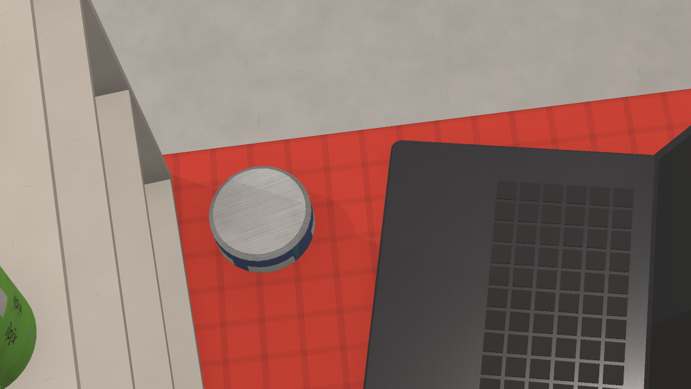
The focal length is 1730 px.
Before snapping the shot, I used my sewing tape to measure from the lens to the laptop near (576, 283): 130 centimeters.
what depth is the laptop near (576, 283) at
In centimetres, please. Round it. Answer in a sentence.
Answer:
The distance from the camera to the laptop near (576, 283) is 130 centimeters.
